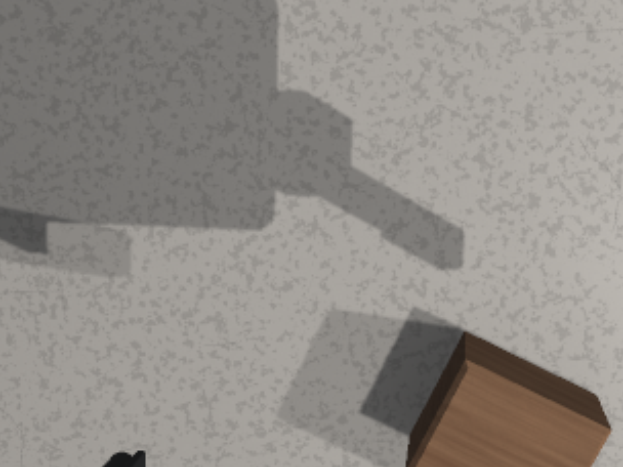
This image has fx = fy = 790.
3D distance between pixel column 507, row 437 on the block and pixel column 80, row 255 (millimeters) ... 119
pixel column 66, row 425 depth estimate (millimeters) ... 230
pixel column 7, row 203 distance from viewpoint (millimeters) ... 219
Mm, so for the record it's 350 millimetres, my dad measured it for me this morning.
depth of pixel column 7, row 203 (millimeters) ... 350
